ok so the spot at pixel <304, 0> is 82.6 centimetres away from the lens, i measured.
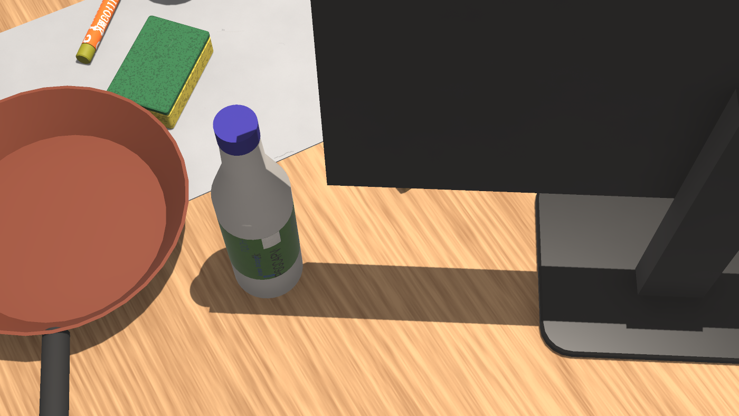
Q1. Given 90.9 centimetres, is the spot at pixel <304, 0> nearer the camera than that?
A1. Yes.

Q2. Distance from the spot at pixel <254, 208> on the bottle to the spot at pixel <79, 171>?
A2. 21.5 centimetres.

